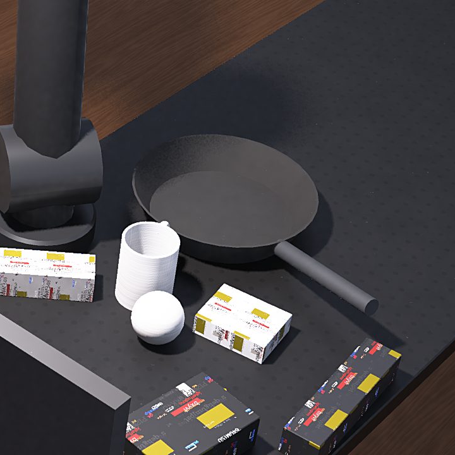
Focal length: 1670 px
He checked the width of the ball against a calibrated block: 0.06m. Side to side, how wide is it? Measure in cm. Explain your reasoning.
Real size = 6.0 cm (from the question)
Answer: 6.0 cm
